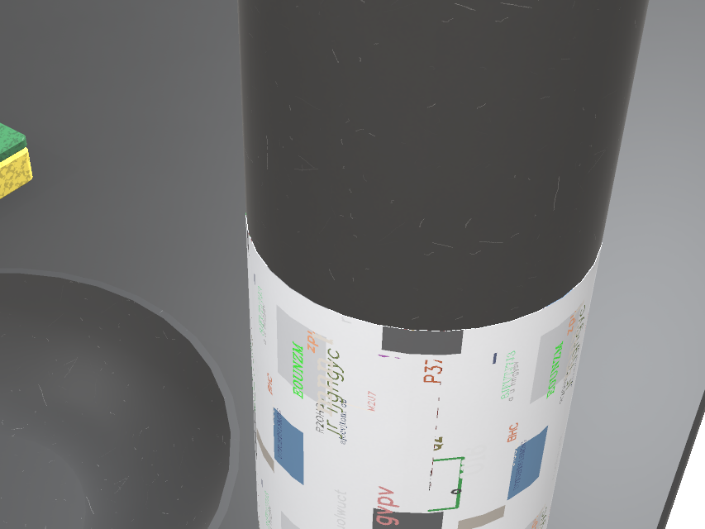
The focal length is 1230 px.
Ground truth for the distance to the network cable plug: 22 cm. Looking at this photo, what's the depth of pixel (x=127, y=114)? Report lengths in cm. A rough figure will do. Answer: 62 cm.
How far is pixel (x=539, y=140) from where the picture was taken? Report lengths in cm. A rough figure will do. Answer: 24 cm.
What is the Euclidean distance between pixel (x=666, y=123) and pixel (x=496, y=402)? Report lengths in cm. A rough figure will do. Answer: 37 cm.
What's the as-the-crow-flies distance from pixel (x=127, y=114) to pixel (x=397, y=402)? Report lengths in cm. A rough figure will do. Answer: 37 cm.
